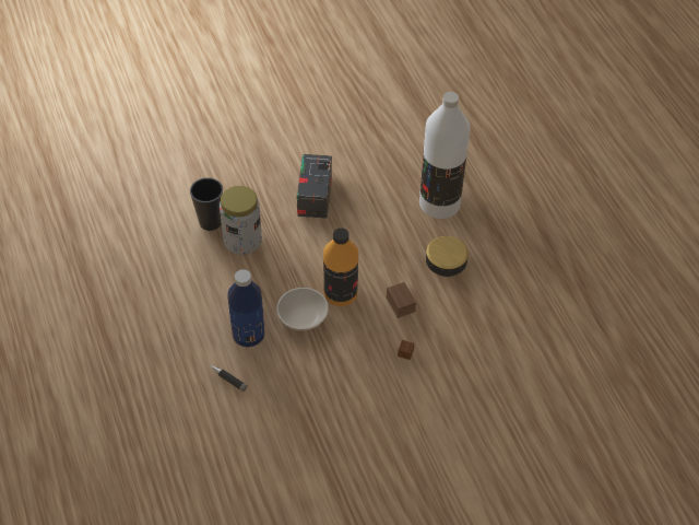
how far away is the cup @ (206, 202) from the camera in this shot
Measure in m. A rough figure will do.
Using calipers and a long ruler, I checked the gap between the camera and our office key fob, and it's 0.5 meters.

2.4 meters

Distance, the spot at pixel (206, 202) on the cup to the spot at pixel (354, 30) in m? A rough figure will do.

0.7 meters

